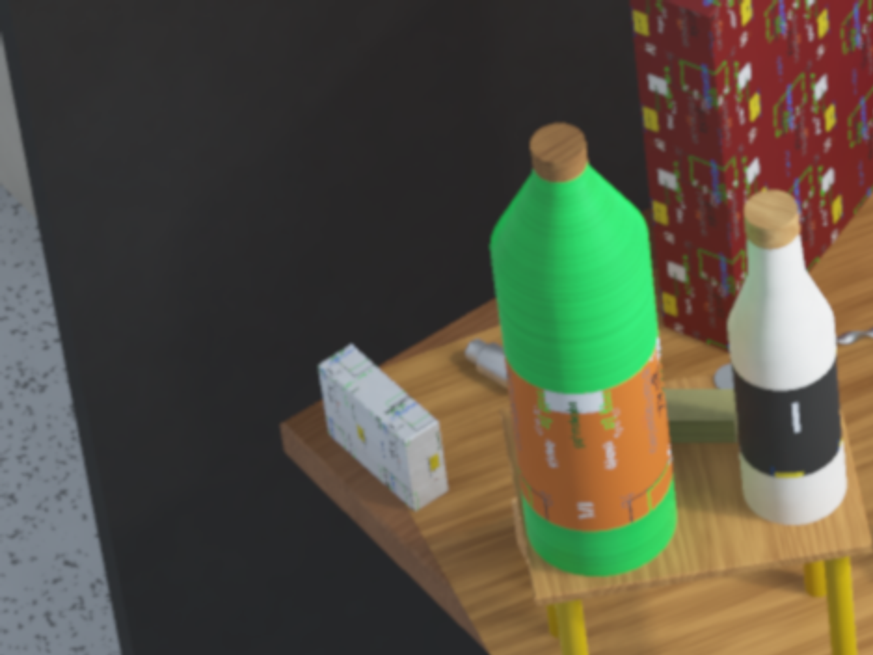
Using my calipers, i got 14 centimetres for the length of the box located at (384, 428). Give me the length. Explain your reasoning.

Actual size ≈ 14.0 cm, as given
No estimate is needed, so the answer is 14.0 cm.
